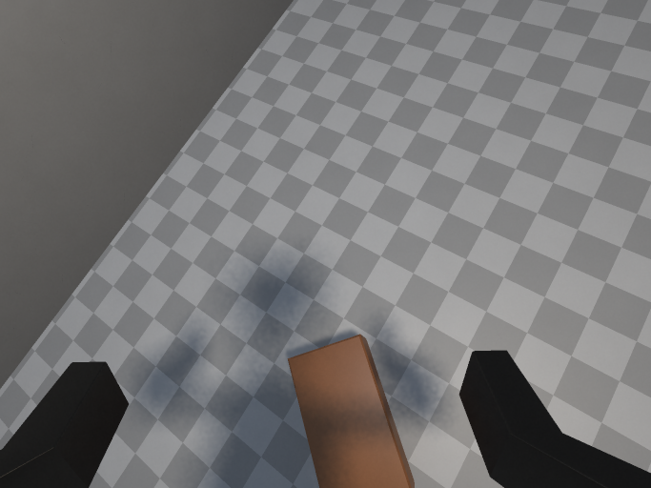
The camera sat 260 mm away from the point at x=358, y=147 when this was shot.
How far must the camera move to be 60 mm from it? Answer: 200 mm
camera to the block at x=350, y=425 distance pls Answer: 172 mm
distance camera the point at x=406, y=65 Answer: 275 mm
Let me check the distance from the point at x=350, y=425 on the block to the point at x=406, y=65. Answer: 253 mm
